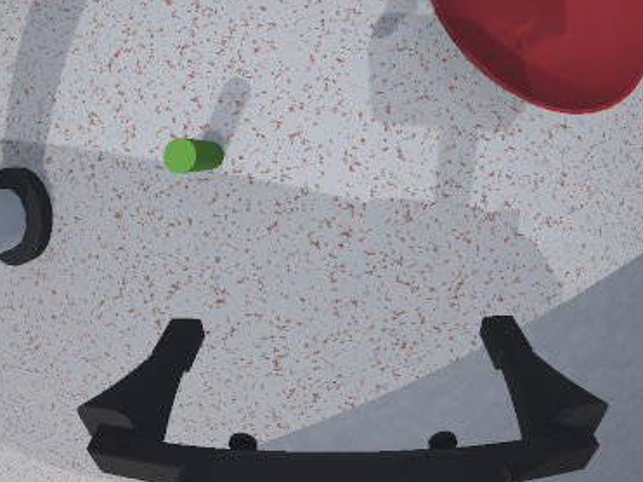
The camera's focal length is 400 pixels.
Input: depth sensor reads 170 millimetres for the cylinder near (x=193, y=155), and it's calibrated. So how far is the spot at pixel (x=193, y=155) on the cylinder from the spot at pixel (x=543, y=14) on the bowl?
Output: 217 millimetres.
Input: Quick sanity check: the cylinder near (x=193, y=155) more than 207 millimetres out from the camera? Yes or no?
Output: No.
